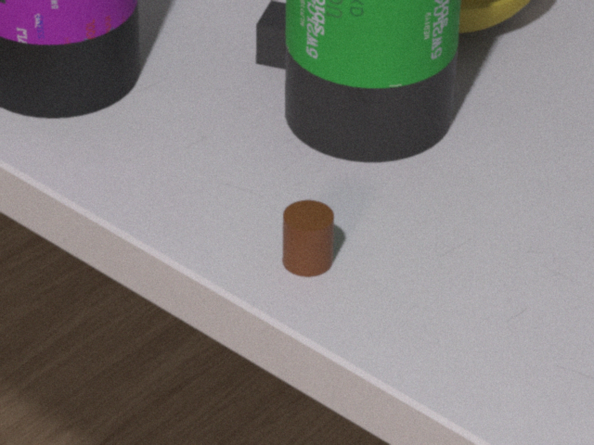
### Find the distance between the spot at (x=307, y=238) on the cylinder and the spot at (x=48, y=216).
Taking depth into account, the spot at (x=307, y=238) on the cylinder and the spot at (x=48, y=216) are 130 mm apart.

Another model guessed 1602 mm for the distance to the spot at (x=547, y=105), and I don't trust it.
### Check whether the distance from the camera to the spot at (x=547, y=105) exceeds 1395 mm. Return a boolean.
false

